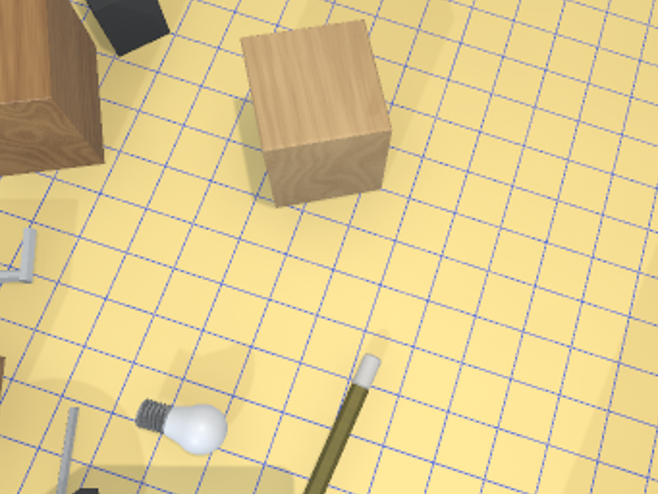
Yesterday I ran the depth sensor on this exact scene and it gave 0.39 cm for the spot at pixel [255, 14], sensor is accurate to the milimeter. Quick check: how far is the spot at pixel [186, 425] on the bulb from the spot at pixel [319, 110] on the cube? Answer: ~13 cm
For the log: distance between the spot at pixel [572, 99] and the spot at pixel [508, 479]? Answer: ~19 cm
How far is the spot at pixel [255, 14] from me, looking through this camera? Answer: 0.39 cm can't be right. It looks like about 29 cm.
